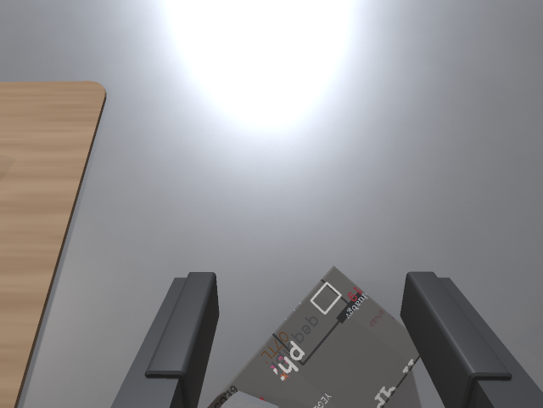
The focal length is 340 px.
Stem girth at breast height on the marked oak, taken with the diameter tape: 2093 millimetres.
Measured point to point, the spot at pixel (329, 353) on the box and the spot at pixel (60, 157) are 175 millimetres apart.
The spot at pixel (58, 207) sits 181 millimetres from the camera.
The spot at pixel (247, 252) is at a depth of 168 millimetres.
